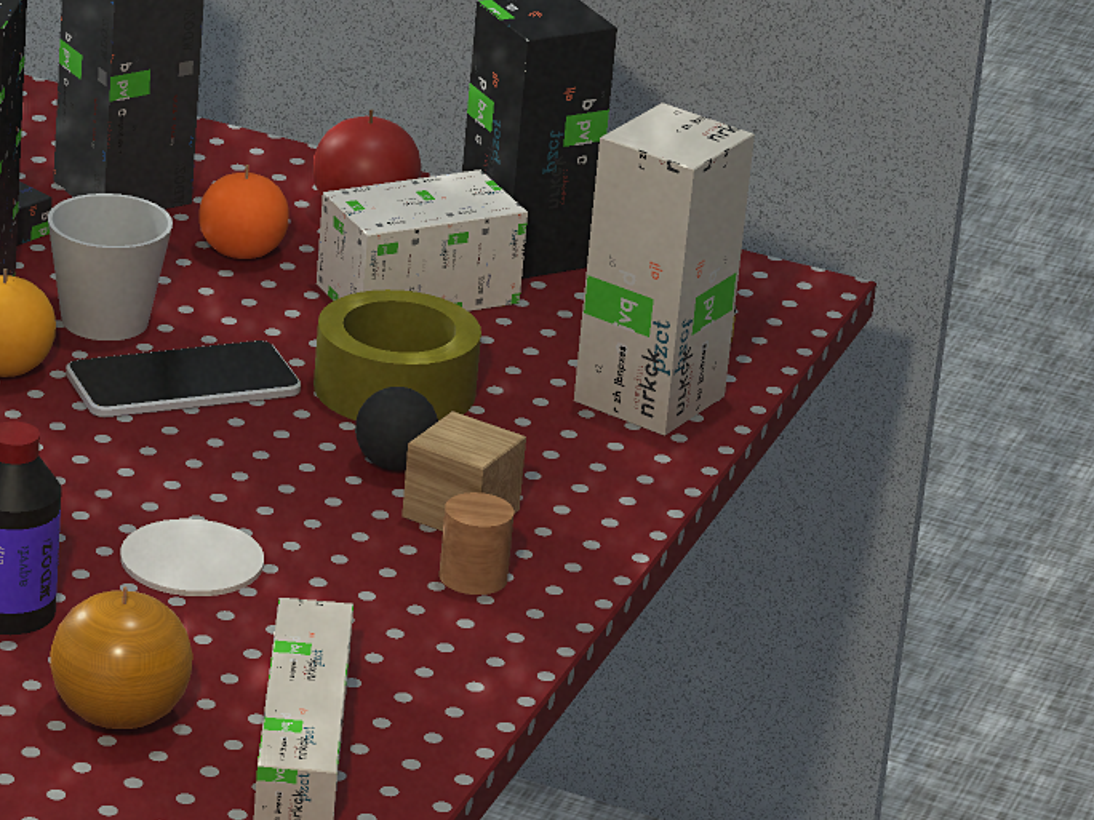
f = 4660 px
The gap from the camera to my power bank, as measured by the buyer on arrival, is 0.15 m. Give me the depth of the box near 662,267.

3.06 m.

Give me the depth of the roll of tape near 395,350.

3.17 m.

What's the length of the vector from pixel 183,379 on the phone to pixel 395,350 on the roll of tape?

0.15 m.

